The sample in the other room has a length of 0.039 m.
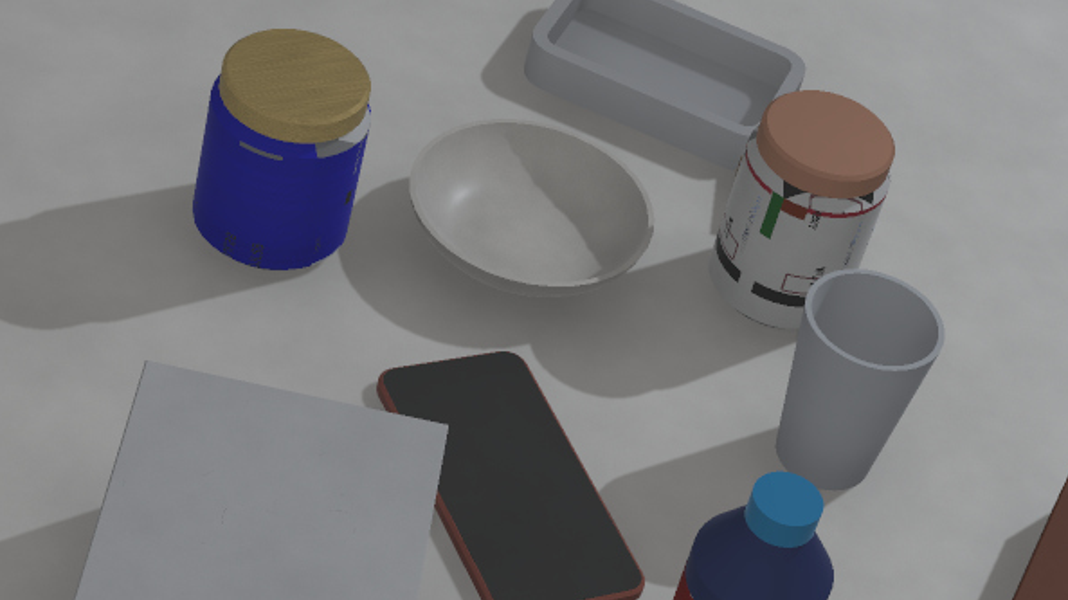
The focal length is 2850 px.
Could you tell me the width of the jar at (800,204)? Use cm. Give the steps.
Depth ≈ 139.4 cm
Edges: (733, 184), (870, 235)
Apparent span = √((870 − 733)² + (235 − 184)²) = 146 px
Actual span = depth × apparent span ÷ focal length = 139.4 × 146 ÷ 2850 = 7.1 cm
